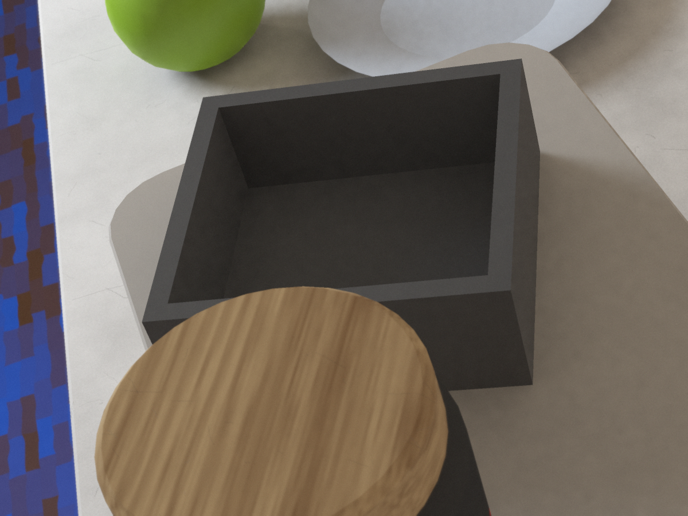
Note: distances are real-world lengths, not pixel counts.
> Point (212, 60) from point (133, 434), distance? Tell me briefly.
roughly 21.4 inches
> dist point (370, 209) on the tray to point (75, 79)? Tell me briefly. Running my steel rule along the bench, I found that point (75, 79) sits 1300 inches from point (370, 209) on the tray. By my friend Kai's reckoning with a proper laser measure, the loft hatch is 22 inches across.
1300 inches can't be right. It looks like about 16.4 inches.
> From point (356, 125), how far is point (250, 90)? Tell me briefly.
They're about 13.5 inches apart.
